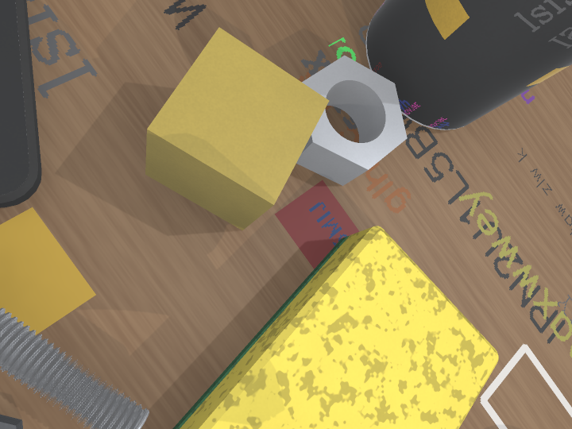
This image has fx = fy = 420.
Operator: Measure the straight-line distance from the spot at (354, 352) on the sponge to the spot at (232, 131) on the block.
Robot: about 7.4 cm
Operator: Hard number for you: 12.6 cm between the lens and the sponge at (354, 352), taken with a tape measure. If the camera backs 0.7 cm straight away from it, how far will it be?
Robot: 13.3 cm
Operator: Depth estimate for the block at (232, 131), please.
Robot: about 11.6 cm
